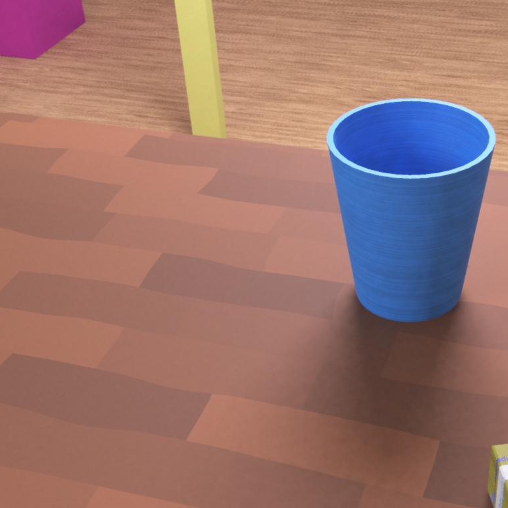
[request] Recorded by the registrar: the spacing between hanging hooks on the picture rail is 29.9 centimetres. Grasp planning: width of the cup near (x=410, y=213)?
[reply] Roughly 7.2 centimetres
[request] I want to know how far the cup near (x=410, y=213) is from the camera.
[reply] Roughly 45.1 centimetres
